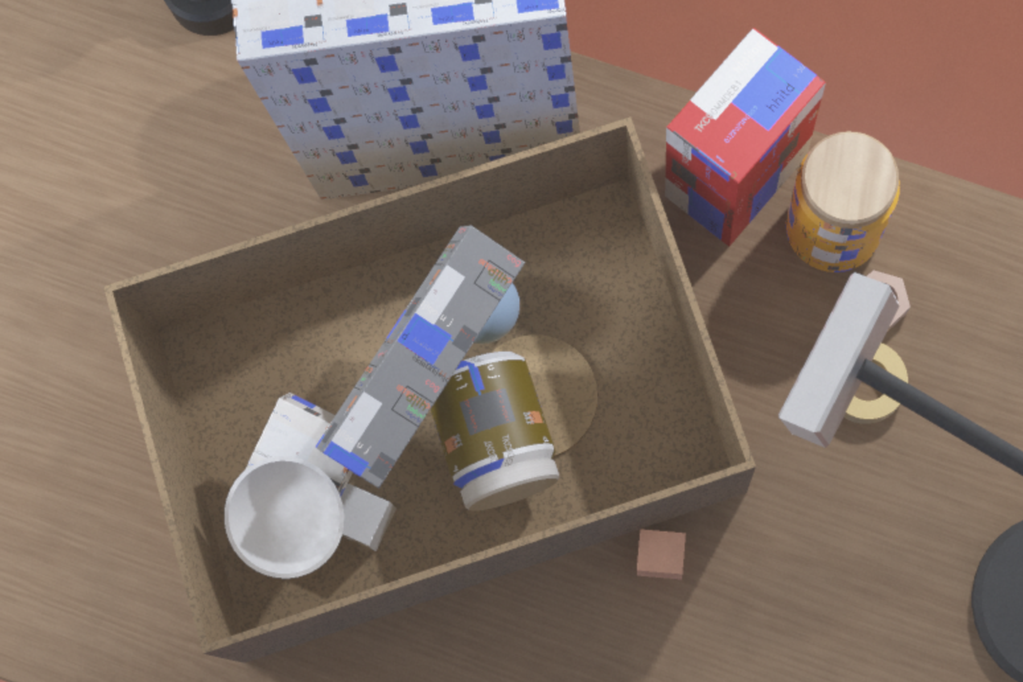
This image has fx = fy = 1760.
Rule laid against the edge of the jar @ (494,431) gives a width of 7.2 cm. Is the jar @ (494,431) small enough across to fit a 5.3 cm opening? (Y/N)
N
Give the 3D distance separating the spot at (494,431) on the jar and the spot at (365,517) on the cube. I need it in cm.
11.4 cm
